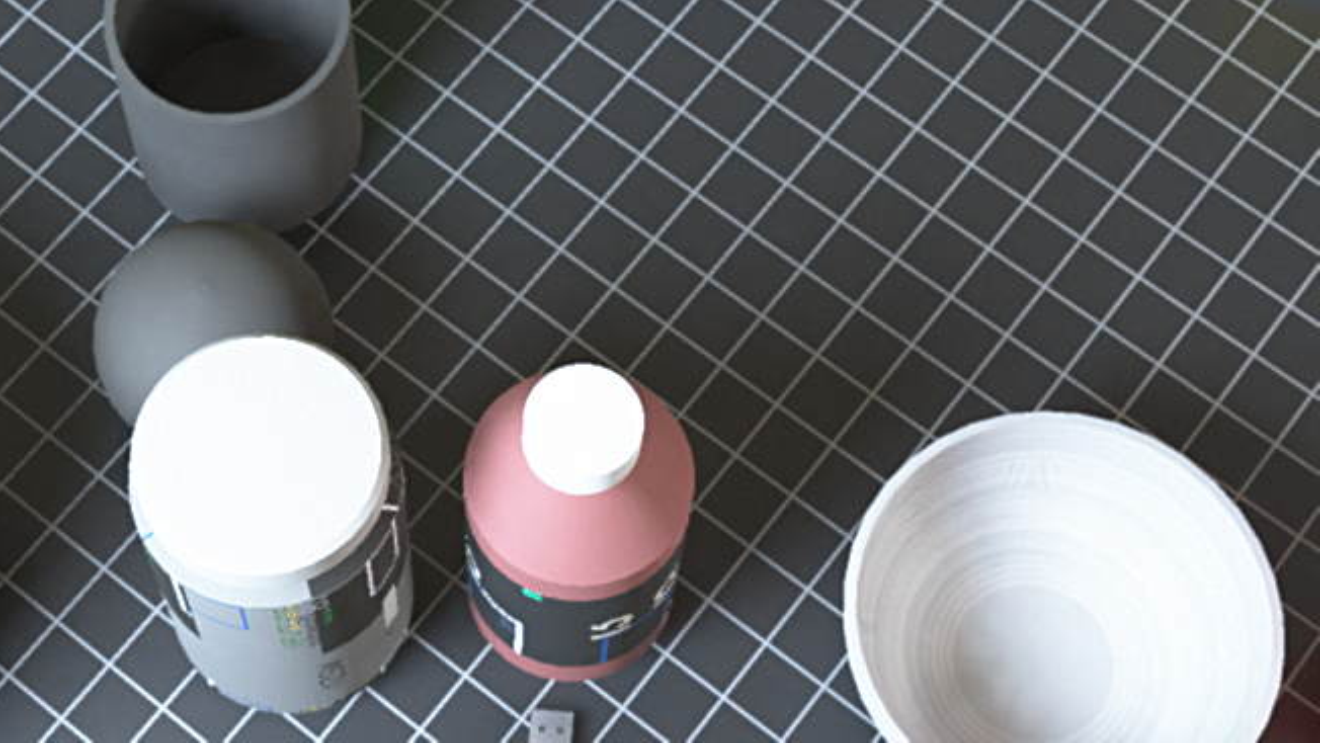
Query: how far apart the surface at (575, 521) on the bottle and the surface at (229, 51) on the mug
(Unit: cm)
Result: ~24.6 cm
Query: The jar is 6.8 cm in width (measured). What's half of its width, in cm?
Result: 3.4 cm
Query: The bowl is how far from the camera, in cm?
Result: ~78.6 cm
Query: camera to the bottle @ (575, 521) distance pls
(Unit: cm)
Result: ~68.7 cm
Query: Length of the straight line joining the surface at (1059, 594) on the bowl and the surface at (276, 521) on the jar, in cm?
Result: ~25.3 cm
